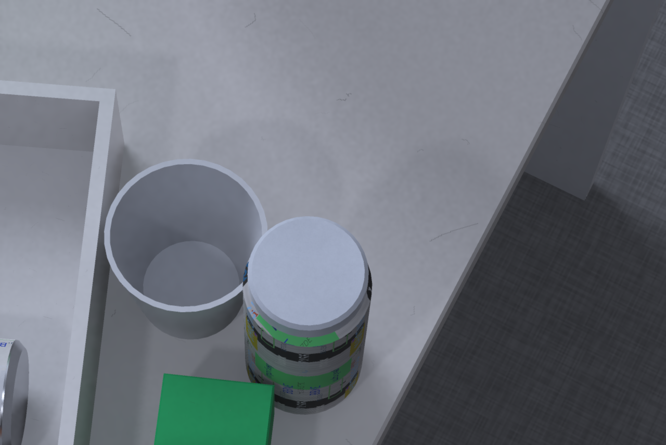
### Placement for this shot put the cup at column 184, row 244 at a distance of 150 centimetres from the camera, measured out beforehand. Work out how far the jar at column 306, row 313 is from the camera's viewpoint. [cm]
129.5 centimetres from the camera.

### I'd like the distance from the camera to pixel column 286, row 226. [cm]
131.4 centimetres.

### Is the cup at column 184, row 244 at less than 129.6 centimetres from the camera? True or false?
false

